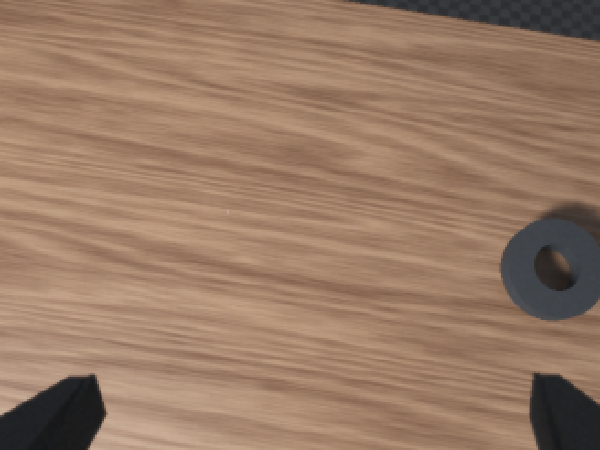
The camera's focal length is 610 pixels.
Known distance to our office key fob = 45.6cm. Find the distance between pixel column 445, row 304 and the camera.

41.5cm from the camera.

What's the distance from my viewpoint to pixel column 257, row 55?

Looks like 46.8cm.

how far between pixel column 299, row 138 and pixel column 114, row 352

Estimated: 18.9cm.

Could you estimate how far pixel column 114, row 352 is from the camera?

Depth: 42cm.

